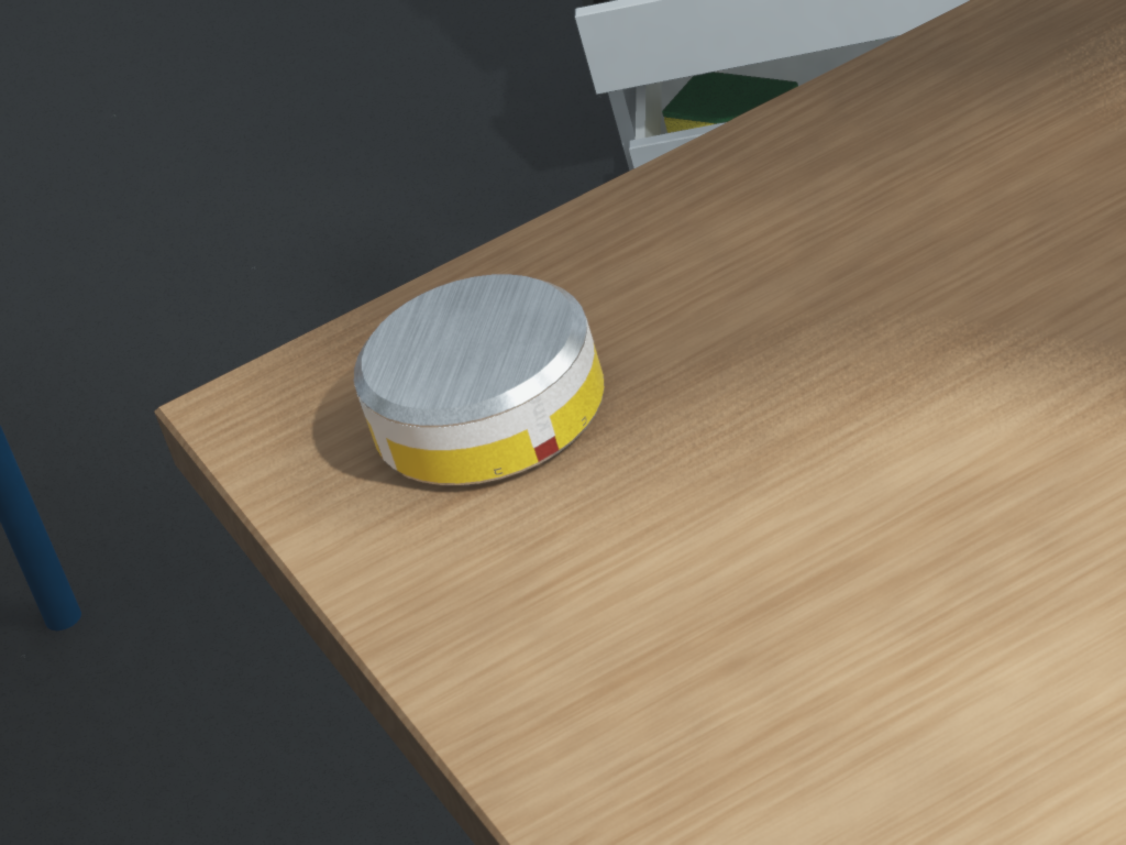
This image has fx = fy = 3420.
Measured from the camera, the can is 118.2 cm away.
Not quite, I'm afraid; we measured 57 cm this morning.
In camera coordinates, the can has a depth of 57 cm.
